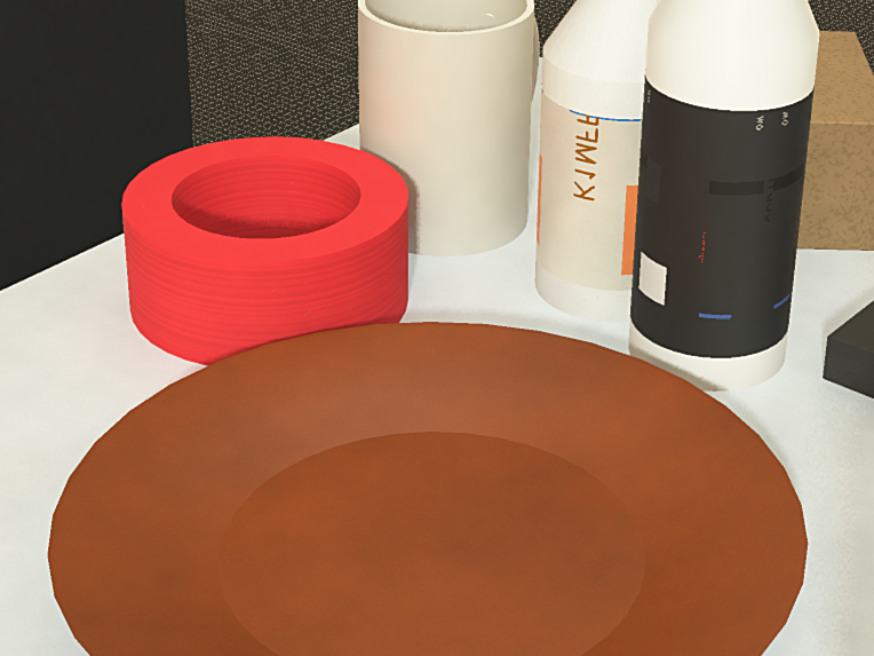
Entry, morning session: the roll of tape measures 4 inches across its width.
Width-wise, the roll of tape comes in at 4 inches.
